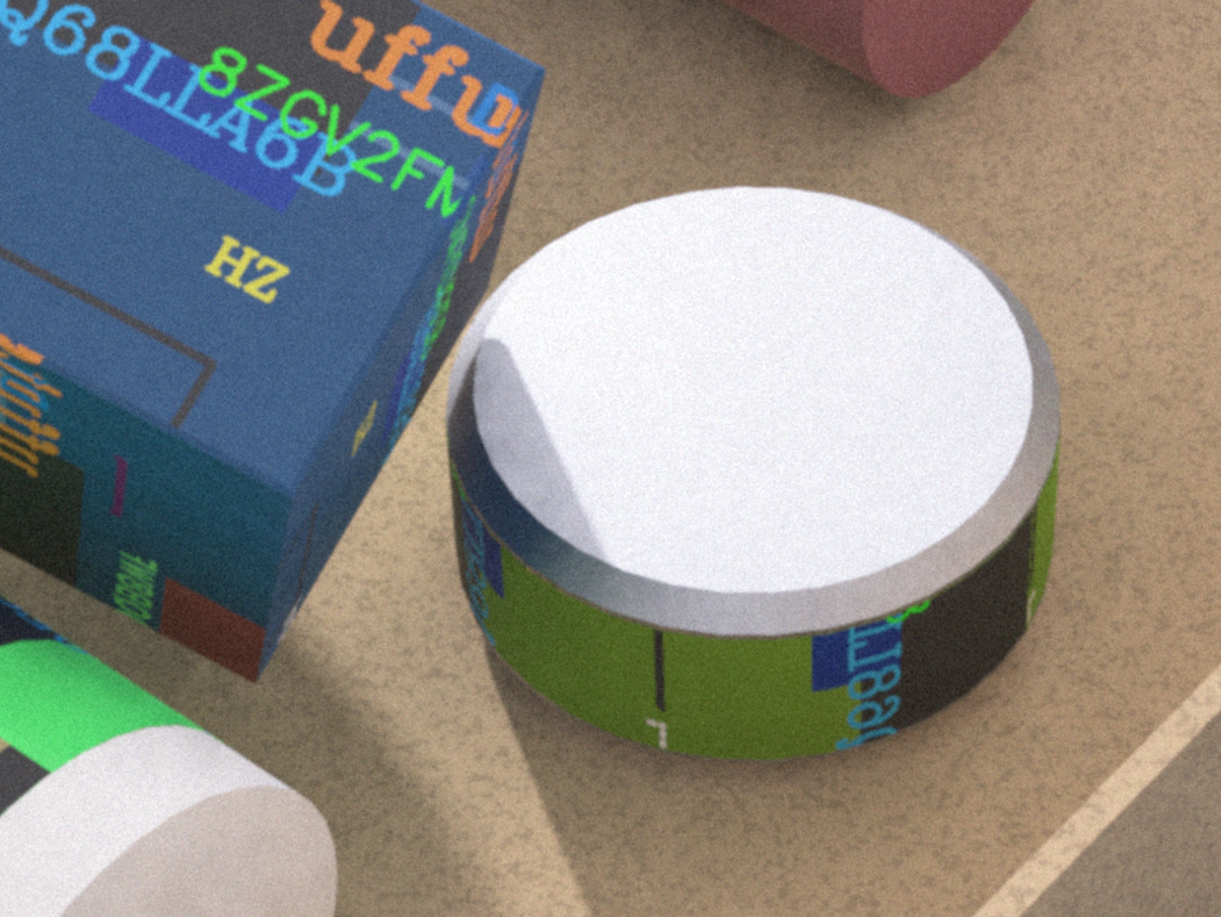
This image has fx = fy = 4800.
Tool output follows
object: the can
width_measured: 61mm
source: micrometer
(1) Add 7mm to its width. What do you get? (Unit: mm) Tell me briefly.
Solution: That comes to 68mm.
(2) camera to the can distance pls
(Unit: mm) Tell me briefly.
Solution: The camera is 481mm from the can.
